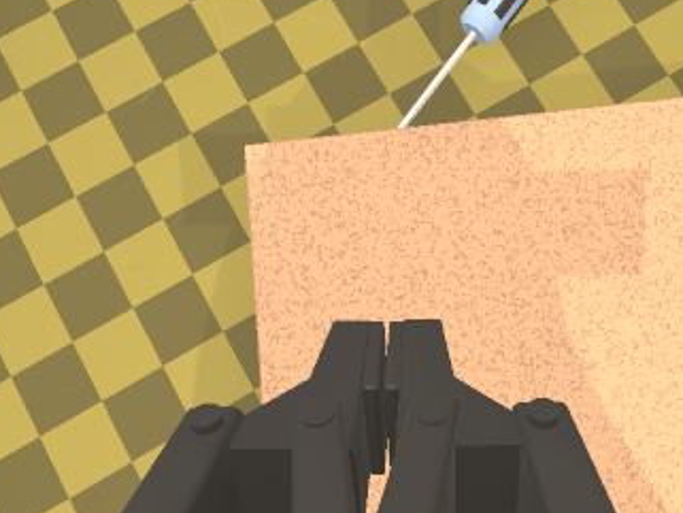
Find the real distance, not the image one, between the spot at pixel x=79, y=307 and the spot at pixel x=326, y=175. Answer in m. 0.152 m
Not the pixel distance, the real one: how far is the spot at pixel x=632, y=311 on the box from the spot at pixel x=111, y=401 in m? 0.231 m
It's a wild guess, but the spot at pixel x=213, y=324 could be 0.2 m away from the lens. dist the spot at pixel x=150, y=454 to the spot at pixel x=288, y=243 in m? 0.134 m
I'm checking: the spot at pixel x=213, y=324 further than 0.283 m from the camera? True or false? true
